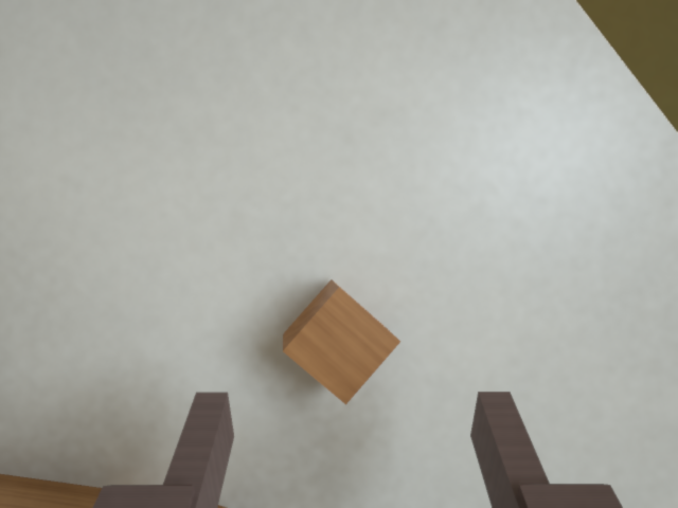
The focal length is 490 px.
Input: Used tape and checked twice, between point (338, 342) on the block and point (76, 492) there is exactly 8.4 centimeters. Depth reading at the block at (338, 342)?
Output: 12.1 centimeters
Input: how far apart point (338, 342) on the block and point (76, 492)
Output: 8.4 centimeters
